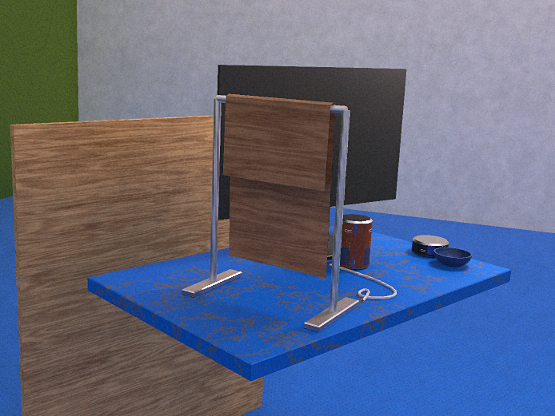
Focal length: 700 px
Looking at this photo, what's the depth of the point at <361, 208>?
5.2 m
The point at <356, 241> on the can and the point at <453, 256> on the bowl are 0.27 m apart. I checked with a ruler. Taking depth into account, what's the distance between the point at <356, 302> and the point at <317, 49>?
4.01 m
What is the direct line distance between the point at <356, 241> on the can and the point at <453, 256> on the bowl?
0.27 m
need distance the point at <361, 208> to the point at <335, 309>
4.01 m
